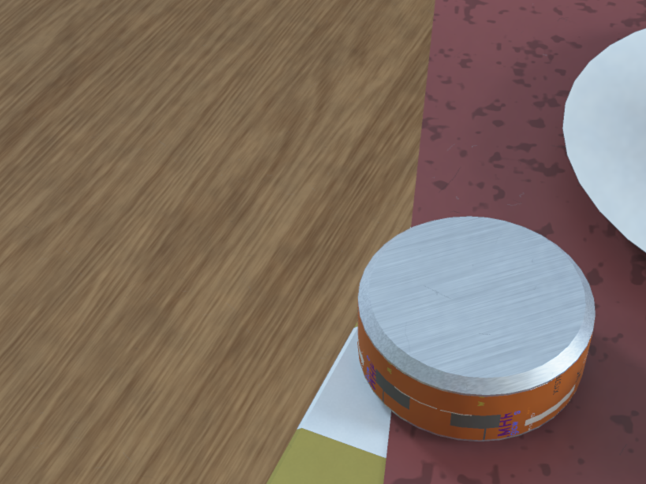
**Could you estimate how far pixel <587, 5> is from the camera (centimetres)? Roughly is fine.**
57

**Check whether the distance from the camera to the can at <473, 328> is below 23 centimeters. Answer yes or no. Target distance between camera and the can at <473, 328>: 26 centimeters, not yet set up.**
no

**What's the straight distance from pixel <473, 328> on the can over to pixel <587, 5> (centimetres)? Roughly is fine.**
27

